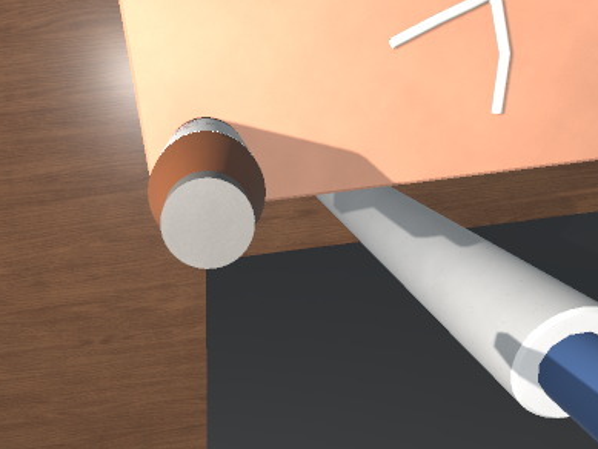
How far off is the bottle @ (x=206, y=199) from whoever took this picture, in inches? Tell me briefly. Looks like 6 inches.
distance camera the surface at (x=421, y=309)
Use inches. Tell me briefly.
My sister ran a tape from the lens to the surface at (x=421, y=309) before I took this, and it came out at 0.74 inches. Roughly 32 inches. The 0.74 inches figure must have the wrong number or unit.
